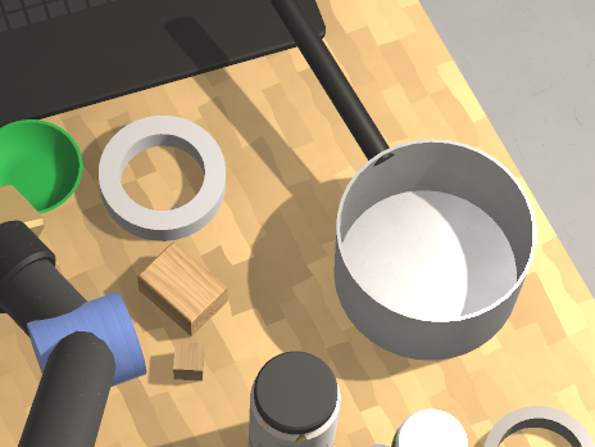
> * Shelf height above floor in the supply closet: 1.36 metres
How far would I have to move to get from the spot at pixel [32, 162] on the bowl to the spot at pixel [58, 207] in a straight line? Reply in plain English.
The spot at pixel [32, 162] on the bowl and the spot at pixel [58, 207] are 0.05 metres apart.
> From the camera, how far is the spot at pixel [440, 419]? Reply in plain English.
The camera sees the spot at pixel [440, 419] at a depth of 1.72 metres.
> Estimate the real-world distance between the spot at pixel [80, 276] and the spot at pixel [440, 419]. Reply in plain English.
Measured point to point, the spot at pixel [80, 276] and the spot at pixel [440, 419] are 0.38 metres apart.
